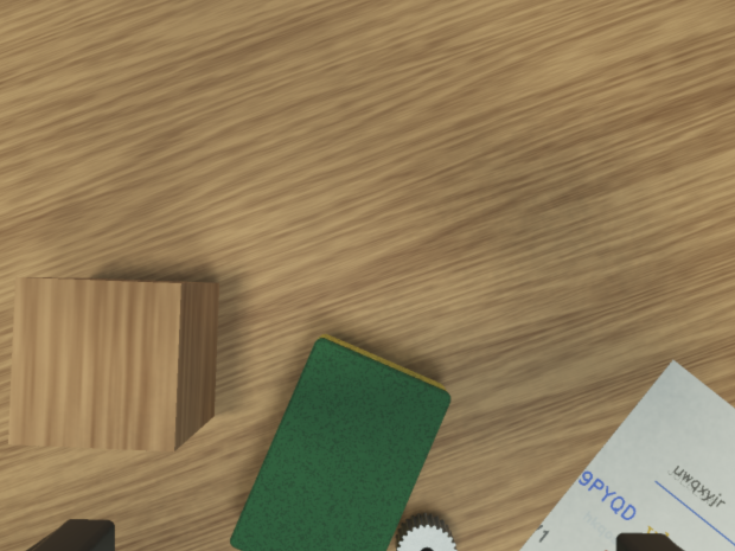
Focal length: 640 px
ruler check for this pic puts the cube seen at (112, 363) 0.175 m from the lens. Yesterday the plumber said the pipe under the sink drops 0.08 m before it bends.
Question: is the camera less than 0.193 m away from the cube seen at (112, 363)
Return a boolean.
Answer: true

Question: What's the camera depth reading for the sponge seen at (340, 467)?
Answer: 0.201 m

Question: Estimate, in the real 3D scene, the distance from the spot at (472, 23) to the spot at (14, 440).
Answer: 0.193 m

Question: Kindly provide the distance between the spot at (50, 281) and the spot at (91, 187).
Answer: 0.057 m

